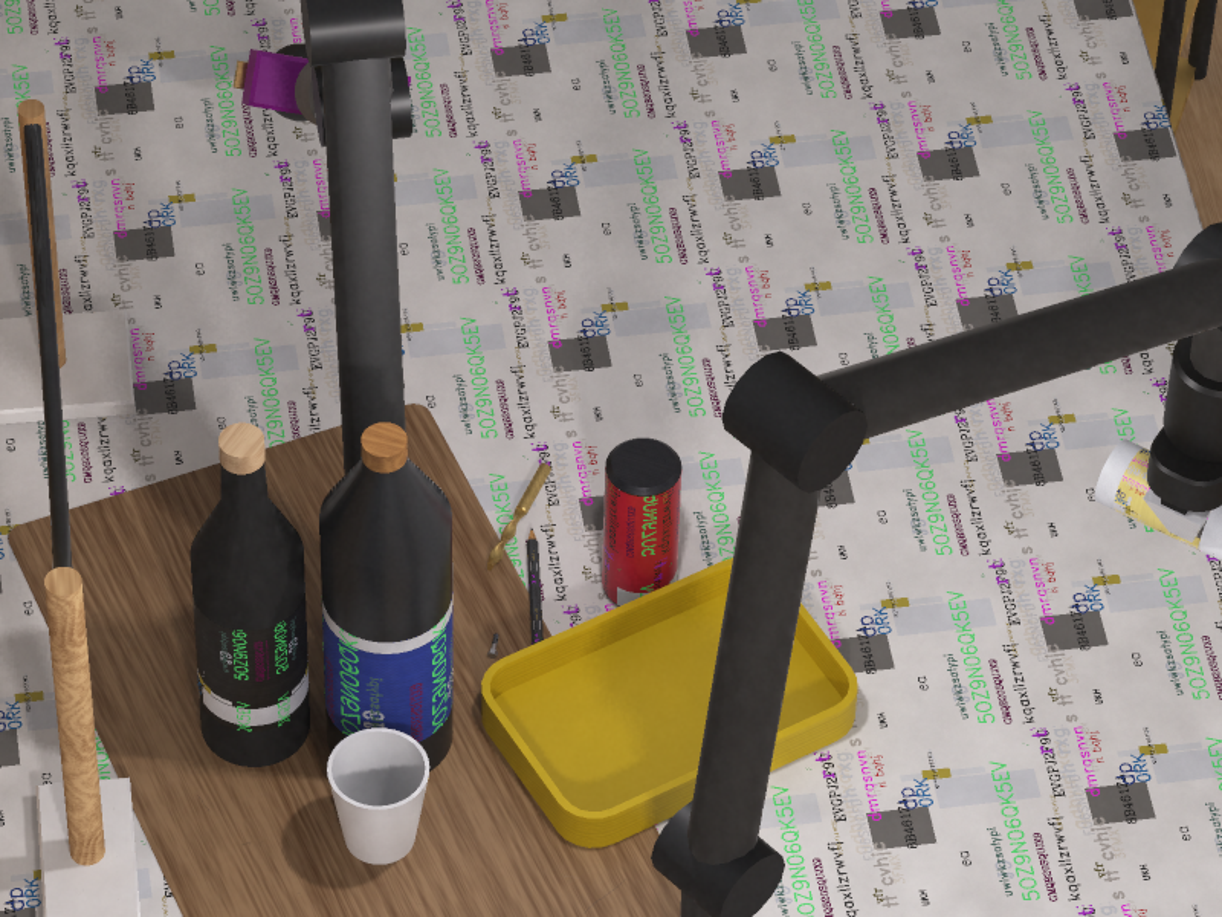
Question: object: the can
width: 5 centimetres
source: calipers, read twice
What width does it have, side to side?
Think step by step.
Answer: Actual size = 5.0 cm, as given
So the width is 5.0 cm.
